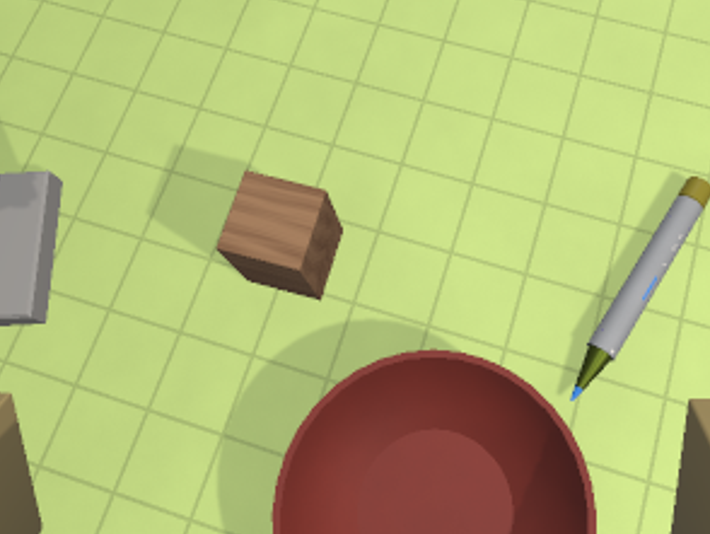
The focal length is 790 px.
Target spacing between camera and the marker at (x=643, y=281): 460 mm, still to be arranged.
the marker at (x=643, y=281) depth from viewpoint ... 339 mm
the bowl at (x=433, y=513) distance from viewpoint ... 335 mm
